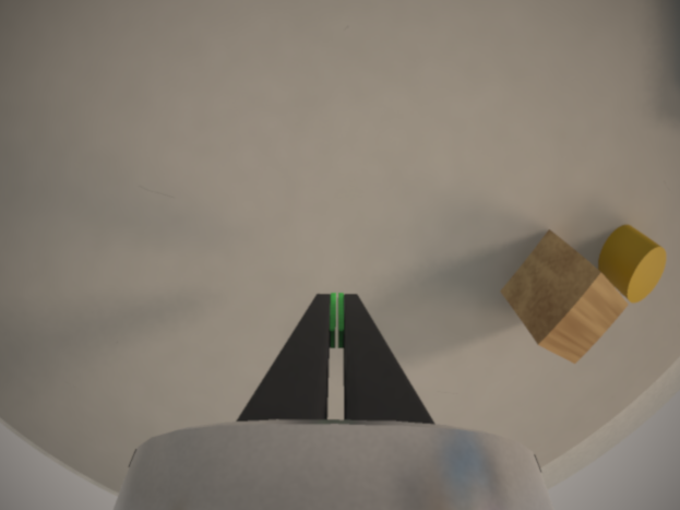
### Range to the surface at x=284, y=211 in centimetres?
~13.5 centimeters

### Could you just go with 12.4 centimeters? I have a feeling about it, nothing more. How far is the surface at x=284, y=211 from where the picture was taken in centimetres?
~13.5 centimeters

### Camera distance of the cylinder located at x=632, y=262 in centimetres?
~13 centimeters

